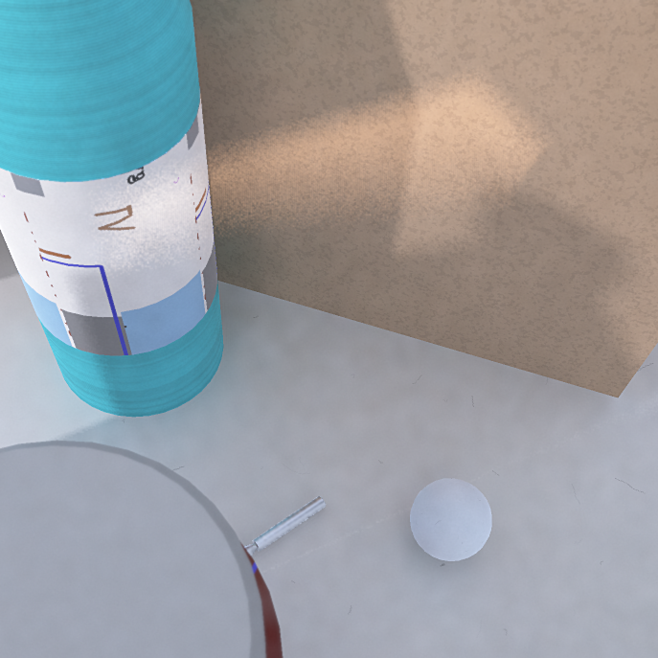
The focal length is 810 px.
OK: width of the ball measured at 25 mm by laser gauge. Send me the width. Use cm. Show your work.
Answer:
Real span = 2.5 cm, as given
There's nothing to calculate: the width is 2.5 cm.
